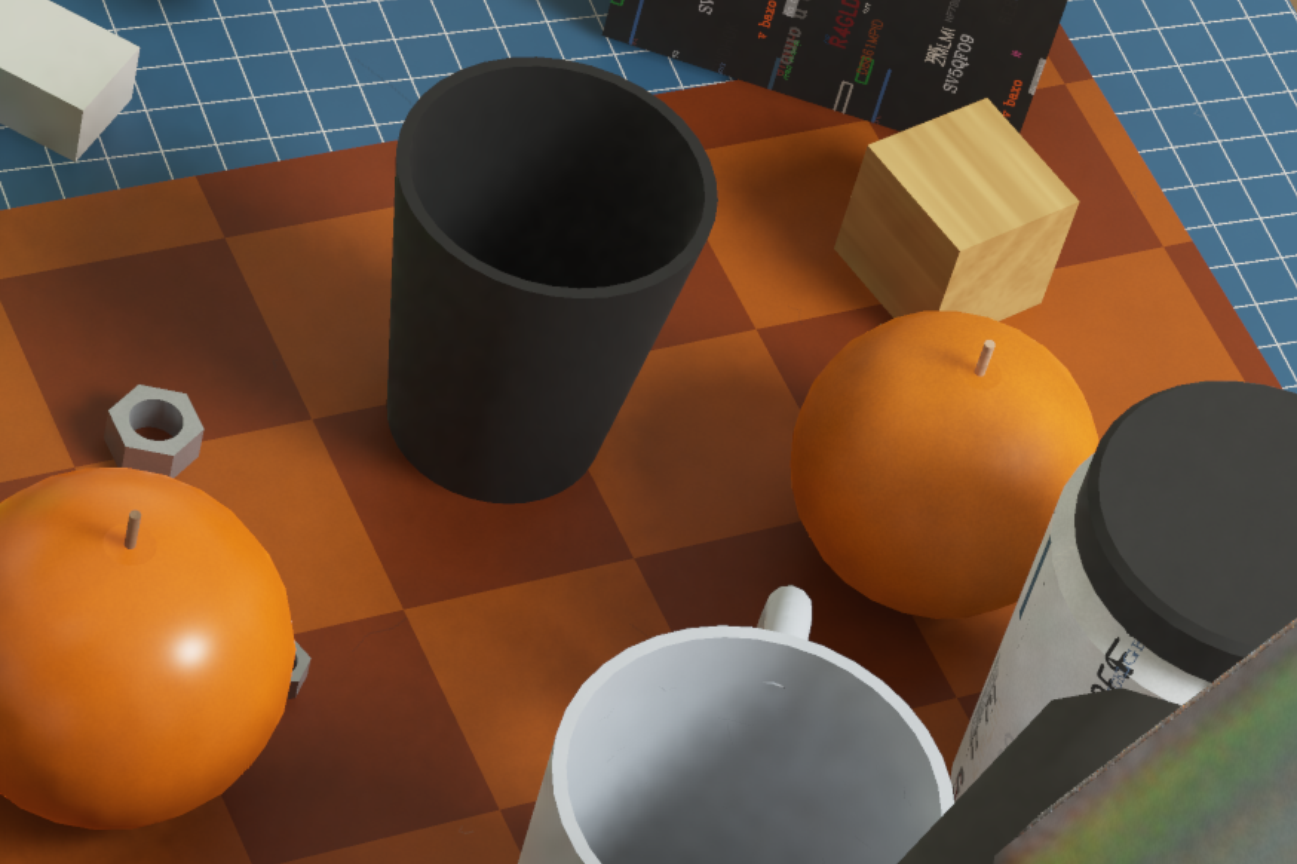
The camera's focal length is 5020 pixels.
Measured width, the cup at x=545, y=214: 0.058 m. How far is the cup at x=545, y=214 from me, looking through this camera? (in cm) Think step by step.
Actual span ≈ 5.8 cm (as stated)
Edges: (393, 212), (653, 342)
Span in the image = √((653 − 393)² + (342 − 212)²) = 291 px
Distance = focal length × actual span / span in the image = 5020 × 5.8 / 291 = 100.1 cm
